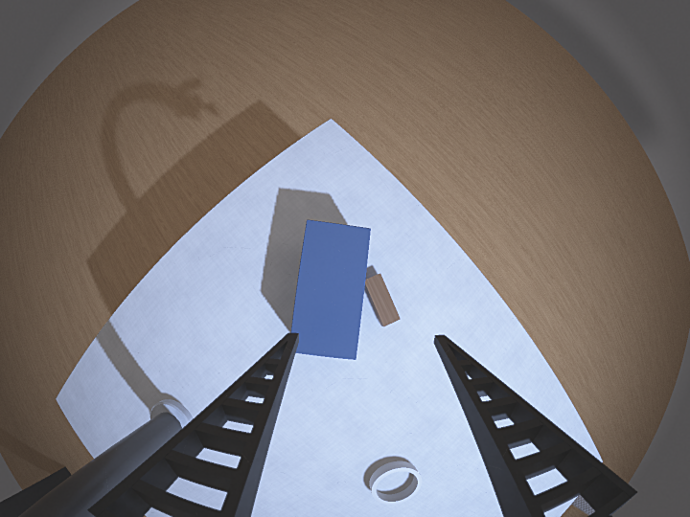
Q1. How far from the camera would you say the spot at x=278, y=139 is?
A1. 132.1 cm

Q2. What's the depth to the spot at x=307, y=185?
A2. 44.5 cm

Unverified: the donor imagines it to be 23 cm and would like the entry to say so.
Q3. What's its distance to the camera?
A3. 44.5 cm

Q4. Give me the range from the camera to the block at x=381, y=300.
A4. 40.4 cm

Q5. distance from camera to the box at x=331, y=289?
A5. 32.1 cm

